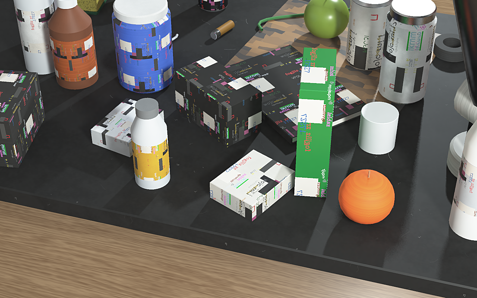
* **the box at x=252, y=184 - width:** 9.6 cm
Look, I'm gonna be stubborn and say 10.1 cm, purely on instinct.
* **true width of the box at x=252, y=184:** 9.6 cm
